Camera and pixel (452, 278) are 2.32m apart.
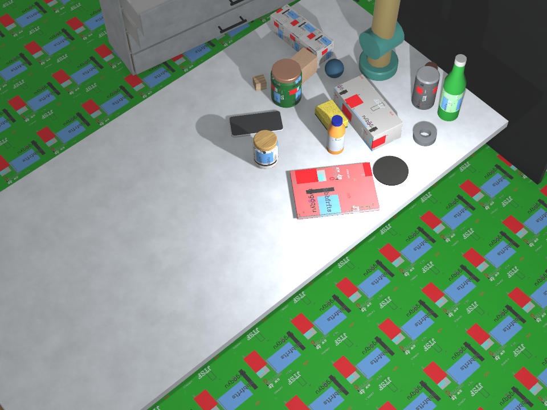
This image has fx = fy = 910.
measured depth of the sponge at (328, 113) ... 1.95m
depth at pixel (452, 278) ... 2.32m
